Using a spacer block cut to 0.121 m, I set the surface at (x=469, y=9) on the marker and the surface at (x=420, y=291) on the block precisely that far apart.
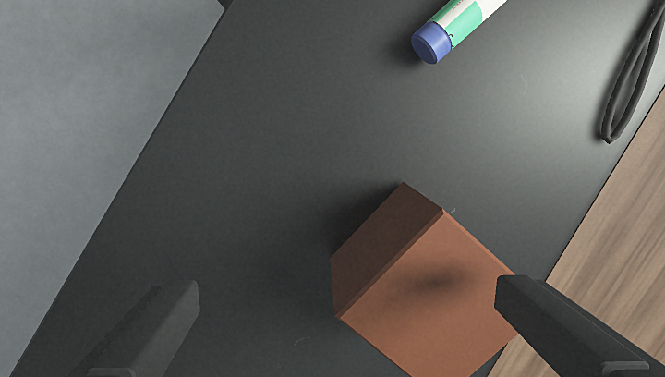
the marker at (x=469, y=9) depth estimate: 0.145 m
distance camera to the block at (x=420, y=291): 0.125 m
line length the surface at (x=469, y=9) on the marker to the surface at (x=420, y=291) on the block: 0.121 m
